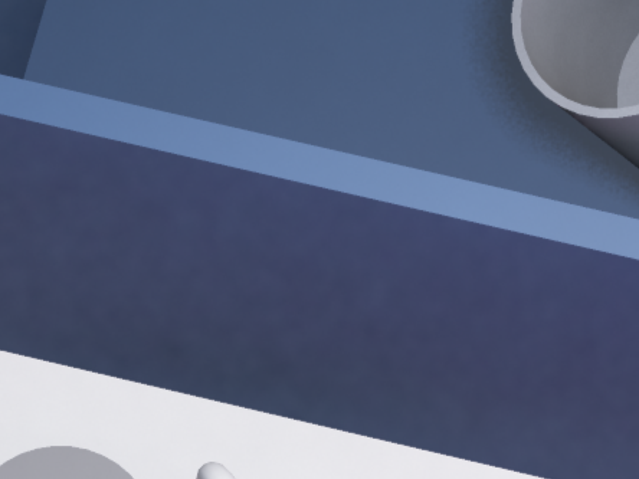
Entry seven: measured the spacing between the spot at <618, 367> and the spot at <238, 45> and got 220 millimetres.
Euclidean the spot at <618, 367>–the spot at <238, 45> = 220 millimetres
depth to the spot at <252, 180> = 1005 millimetres
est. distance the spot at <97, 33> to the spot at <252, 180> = 235 millimetres
